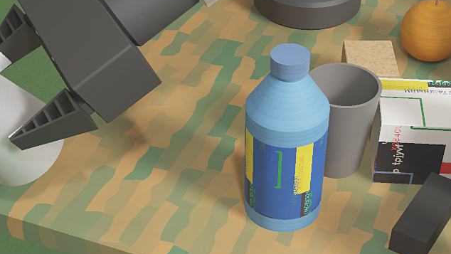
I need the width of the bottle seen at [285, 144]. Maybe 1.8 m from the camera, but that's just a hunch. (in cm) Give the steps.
Depth ~ 63.5 cm
Edge pixels: (245, 136), (326, 139)
Span in the image = sqrt((326 - 245)**2 + (139 - 136)**2) = 81 px
Focal length ~ 800 px
Real span = depth * span in the image / focal length = 63.5 * 81 / 800 = 6.4 cm
